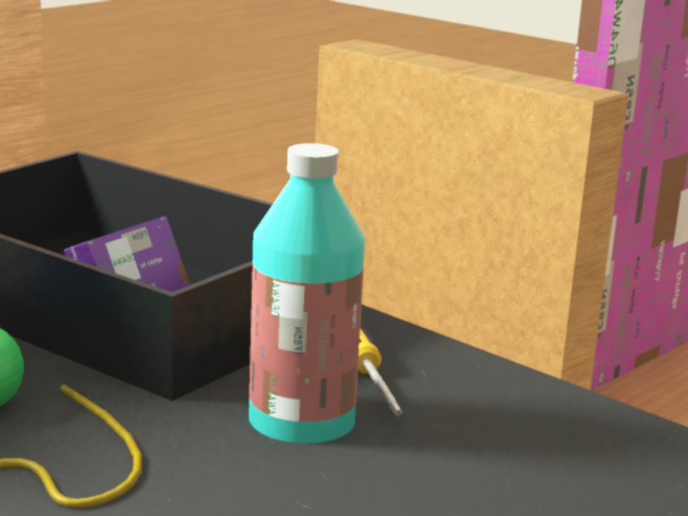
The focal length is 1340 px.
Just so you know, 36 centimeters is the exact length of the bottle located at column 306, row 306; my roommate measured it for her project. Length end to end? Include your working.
True size = 36.0 cm (given)
There's nothing to calculate: the length is 36.0 cm.
